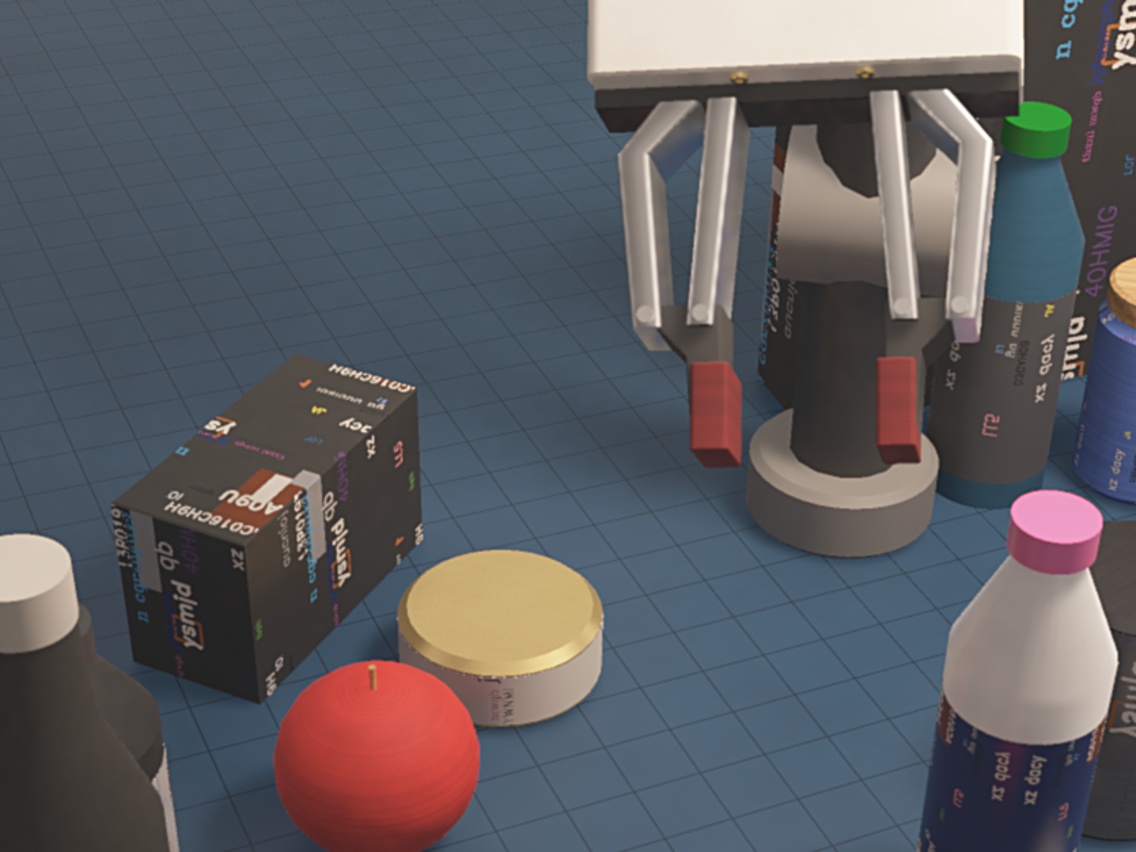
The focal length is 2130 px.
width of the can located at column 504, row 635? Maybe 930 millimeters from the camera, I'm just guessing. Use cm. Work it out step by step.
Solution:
Distance from the camera ≈ 87.6 cm
Endpoints: (398, 639), (601, 639)
Apparent size = 601 - 398 = 203 px
Physical size = distance from the camera * apparent size / focal length = 87.6 * 203 / 2130 = 8.3 cm
